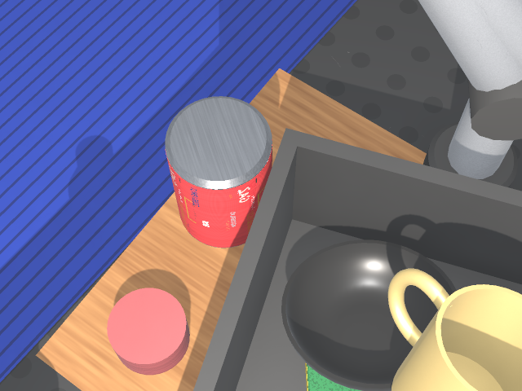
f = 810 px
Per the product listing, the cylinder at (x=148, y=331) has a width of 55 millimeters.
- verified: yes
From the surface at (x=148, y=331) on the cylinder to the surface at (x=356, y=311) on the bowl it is 148 millimeters.
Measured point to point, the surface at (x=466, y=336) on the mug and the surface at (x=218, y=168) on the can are 191 millimeters apart.
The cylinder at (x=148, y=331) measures 55 millimeters across.
